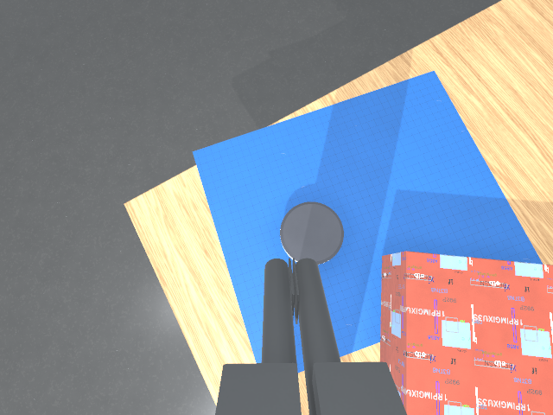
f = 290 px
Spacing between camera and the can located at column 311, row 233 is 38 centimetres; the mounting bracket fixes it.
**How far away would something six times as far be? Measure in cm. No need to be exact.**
228 centimetres.

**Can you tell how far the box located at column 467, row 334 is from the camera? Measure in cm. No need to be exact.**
30 centimetres.

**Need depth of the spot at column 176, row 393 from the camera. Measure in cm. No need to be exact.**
93 centimetres.

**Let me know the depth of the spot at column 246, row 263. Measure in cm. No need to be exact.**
41 centimetres.

